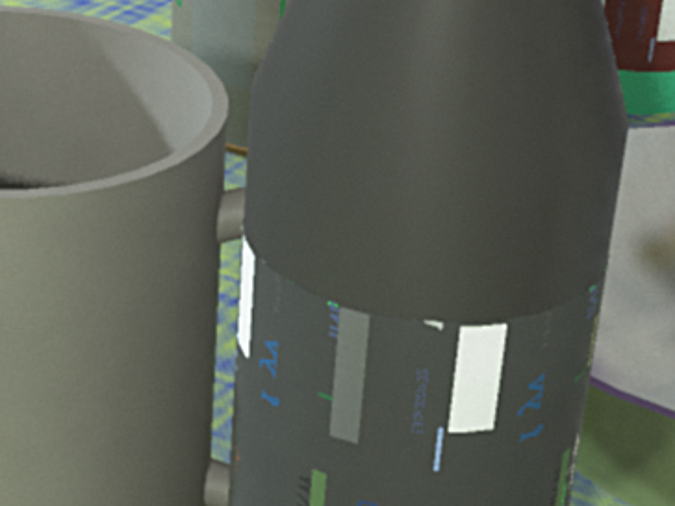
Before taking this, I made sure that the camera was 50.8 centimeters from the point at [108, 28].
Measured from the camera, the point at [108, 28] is 50.8 centimeters away.
